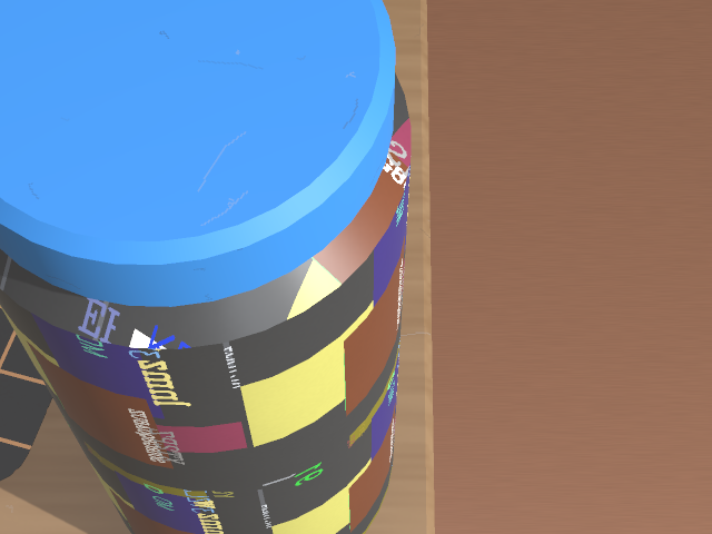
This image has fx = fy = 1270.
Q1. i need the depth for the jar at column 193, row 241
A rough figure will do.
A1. 15 cm

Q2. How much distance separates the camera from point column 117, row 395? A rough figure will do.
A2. 18 cm

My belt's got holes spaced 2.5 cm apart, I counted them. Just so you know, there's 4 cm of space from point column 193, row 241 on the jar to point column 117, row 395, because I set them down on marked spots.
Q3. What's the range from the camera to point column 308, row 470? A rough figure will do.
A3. 21 cm

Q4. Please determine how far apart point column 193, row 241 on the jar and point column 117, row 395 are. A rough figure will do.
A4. 4 cm

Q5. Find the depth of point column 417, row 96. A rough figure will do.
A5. 33 cm

